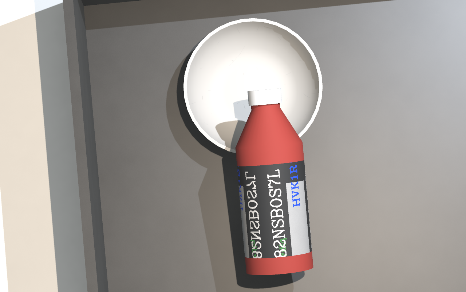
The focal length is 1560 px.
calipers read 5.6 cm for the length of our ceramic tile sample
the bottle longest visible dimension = 16 cm
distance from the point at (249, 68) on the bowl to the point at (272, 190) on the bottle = 15 cm
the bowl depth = 148 cm
